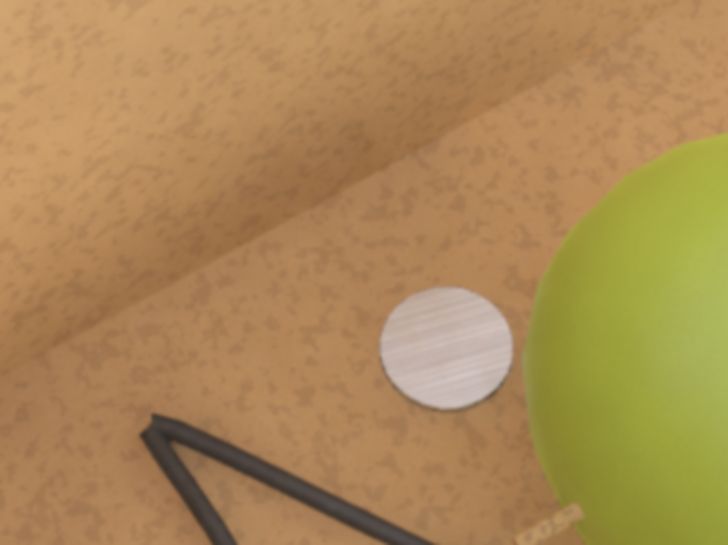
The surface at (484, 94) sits 39.8 centimetres from the camera.
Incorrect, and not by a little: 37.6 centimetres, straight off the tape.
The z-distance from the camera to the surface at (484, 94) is 37.6 centimetres.
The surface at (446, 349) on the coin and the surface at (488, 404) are 1 centimetre apart.
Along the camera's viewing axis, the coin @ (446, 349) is 36.1 centimetres out.
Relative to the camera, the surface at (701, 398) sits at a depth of 29.1 centimetres.
